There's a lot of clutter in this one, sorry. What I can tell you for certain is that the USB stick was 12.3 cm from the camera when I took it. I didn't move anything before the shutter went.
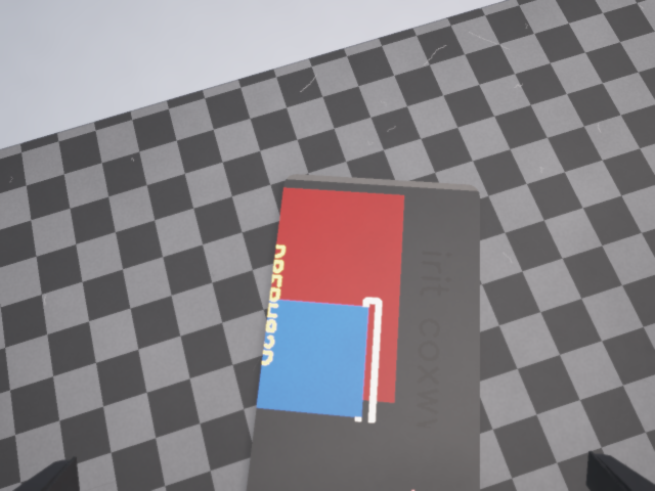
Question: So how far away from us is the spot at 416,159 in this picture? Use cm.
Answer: 14.5

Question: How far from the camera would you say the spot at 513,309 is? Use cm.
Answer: 13.1

